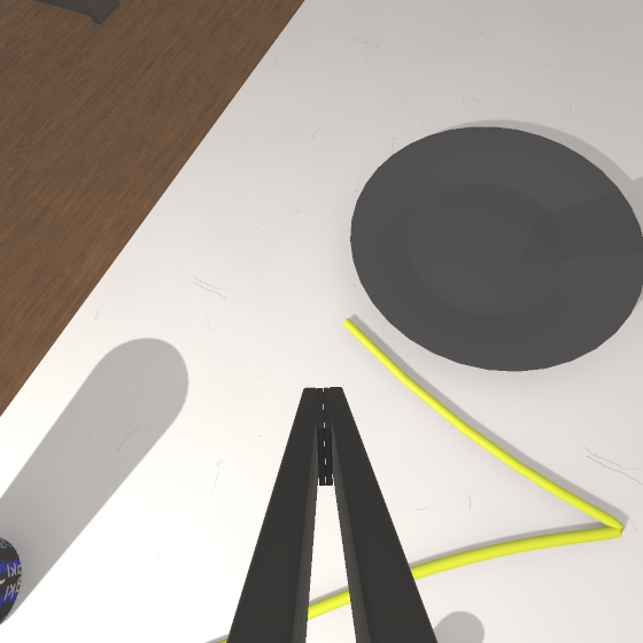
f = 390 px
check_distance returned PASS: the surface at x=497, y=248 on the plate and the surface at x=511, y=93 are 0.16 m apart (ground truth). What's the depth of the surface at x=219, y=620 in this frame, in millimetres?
around 219 mm
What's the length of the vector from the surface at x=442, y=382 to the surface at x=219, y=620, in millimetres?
around 191 mm
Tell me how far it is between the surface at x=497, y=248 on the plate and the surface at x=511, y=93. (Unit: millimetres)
160 mm
